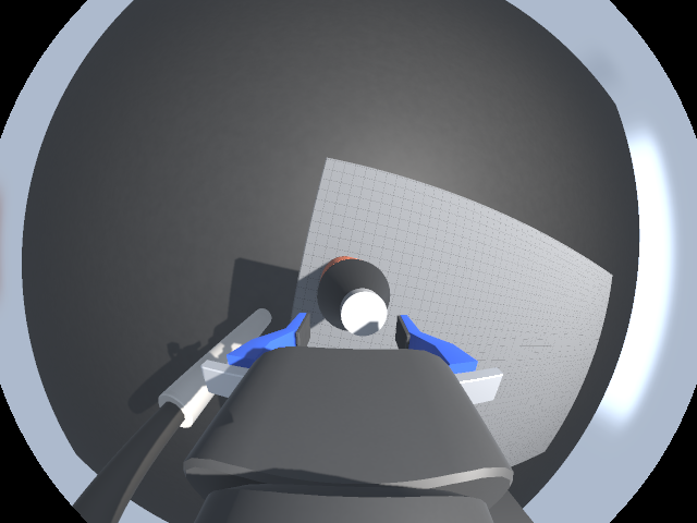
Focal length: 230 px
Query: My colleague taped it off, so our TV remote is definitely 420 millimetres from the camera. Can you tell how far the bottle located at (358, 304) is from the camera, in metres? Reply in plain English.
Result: It's 0.144m away.
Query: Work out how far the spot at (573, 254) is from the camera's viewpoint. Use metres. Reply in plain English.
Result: Looks like 0.385m.
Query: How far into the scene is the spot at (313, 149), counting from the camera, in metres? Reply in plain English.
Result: Around 1.033m.
